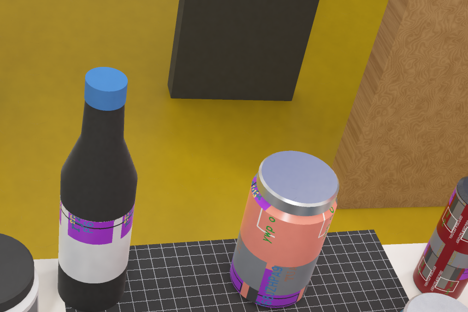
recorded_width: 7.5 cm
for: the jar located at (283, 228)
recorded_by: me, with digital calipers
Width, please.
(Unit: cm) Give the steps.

Physical size = 7.5 cm (your figure)
No estimate is needed, so the answer is 7.5 cm.
